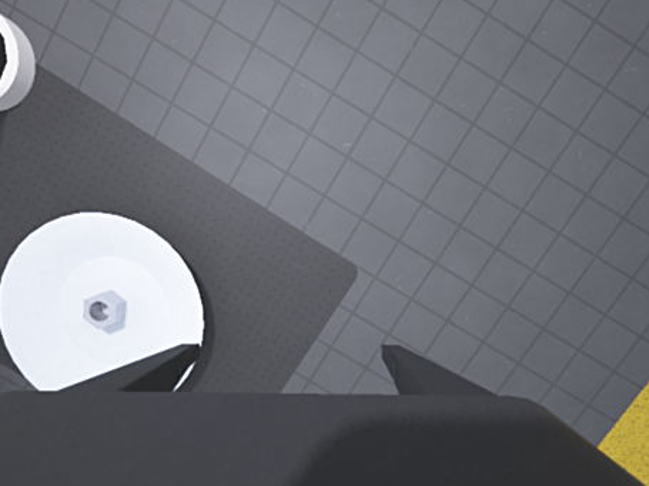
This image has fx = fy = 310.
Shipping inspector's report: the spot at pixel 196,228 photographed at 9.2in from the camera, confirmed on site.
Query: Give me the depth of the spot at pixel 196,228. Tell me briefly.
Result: You said it's 9.2in.
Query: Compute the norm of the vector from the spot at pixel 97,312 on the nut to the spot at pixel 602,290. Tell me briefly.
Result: I get 15.3in.
